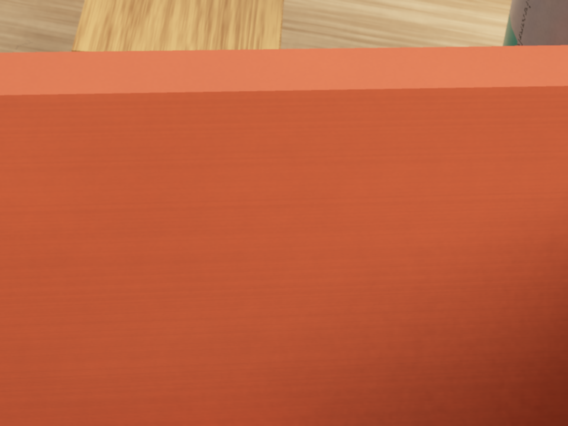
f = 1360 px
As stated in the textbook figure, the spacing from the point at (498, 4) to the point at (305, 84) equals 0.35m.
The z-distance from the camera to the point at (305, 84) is 0.37m.
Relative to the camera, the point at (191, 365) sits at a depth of 0.44m.
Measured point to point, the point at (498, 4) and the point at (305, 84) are 0.35m apart.
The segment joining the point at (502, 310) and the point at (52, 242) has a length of 0.14m.
